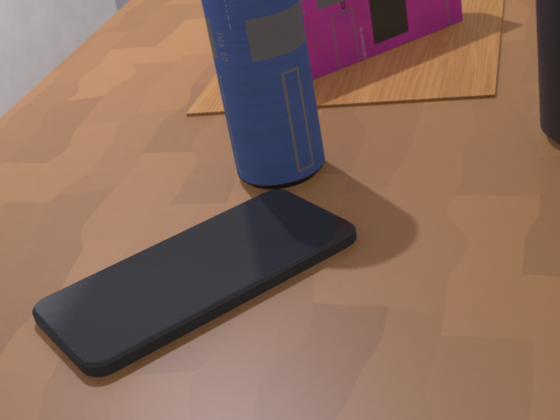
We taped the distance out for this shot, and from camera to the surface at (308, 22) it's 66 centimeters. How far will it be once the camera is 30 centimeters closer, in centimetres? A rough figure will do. 36 centimeters
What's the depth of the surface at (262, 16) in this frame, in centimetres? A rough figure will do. 49 centimeters
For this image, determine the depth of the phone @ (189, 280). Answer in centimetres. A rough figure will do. 46 centimeters
